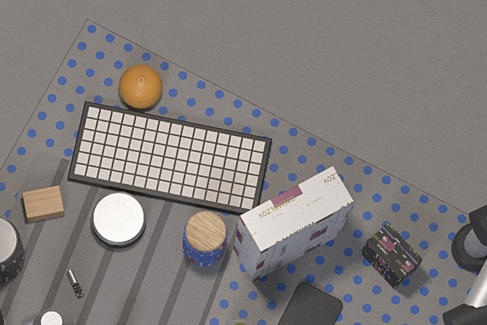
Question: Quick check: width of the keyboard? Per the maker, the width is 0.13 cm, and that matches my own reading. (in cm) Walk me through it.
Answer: 0.13 cm can't be right, so I'll go by the picture.
Depth ≈ 289.8 cm
Endpoints: (161, 199), (177, 120)
Apparent span = √((177 − 161)² + (199 − 120)²) = 81 px
Focal length ≈ 1850 px
Physical span = depth × apparent span / focal length = 289.8 × 81 / 1850 = 12.7 cm
